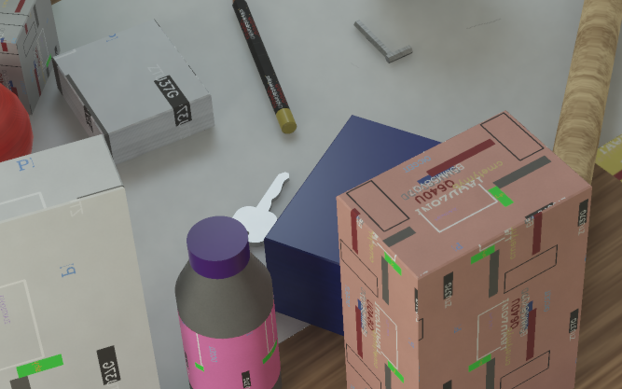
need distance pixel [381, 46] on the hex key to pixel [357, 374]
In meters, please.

About 0.282 m.

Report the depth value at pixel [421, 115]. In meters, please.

About 1.093 m.

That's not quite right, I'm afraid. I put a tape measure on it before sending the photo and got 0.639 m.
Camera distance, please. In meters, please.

0.639 m.

